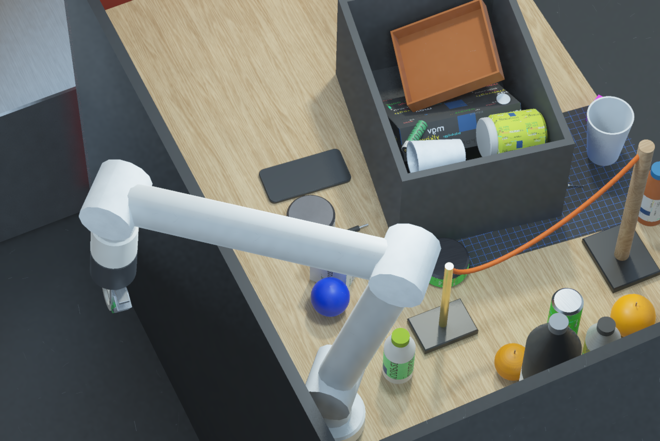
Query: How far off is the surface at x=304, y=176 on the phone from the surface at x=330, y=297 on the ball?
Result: About 29 cm.
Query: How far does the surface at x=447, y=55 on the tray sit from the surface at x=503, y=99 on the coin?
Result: About 13 cm.
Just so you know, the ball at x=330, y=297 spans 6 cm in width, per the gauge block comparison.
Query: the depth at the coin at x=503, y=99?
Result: About 349 cm.
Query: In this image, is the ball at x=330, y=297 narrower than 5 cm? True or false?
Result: False.
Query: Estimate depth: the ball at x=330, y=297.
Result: About 339 cm.
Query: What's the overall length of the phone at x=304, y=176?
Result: About 14 cm.
